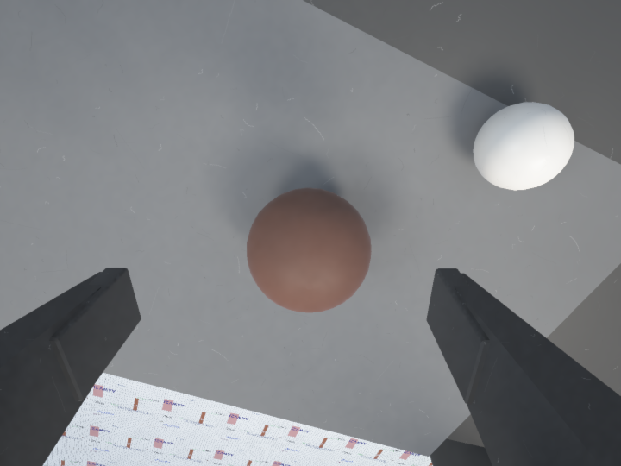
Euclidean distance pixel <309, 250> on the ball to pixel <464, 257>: 13 cm
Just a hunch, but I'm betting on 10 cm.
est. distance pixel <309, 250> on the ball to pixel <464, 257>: 13 cm
